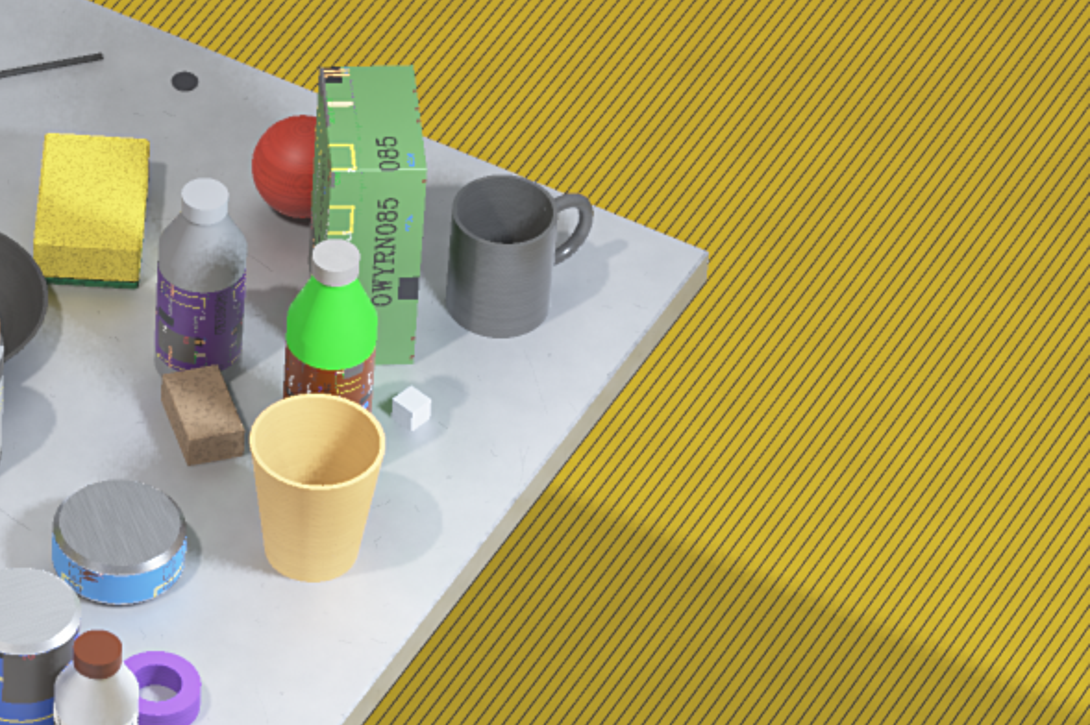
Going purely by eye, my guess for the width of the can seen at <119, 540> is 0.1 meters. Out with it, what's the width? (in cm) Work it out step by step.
Distance from the camera ≈ 516.7 cm
Opposite edges: (52, 541), (185, 541)
Size in the image = 185 − 52 = 133 px
Focal length ≈ 8150 px
Real size = distance from the camera × size in the image ÷ focal length = 516.7 × 133 ÷ 8150 = 8.4 cm
